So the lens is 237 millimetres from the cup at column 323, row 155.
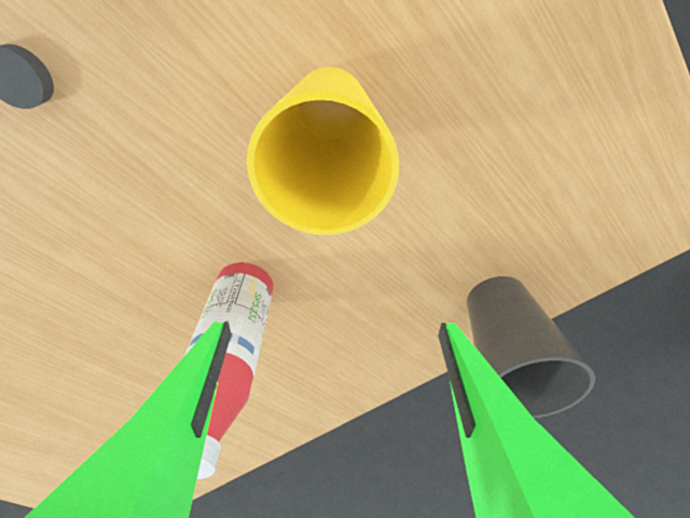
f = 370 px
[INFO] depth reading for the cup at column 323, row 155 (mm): 237
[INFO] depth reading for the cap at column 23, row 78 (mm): 224
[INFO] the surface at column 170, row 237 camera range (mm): 308
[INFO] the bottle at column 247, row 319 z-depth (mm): 279
